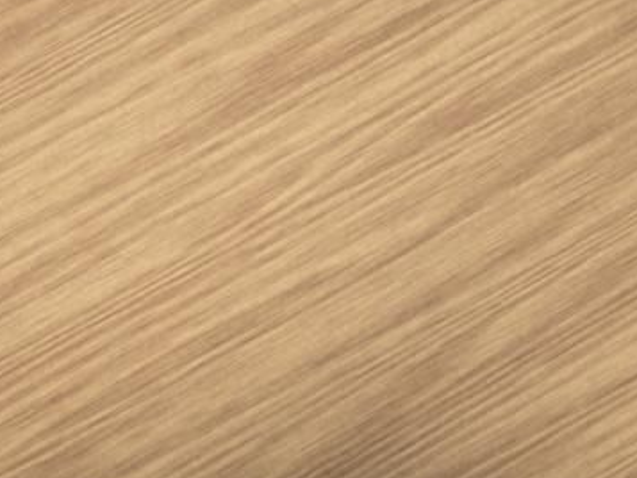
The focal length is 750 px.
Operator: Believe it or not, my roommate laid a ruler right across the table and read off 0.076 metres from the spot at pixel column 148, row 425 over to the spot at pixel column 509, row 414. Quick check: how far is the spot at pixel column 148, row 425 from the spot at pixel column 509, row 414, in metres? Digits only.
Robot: 0.076
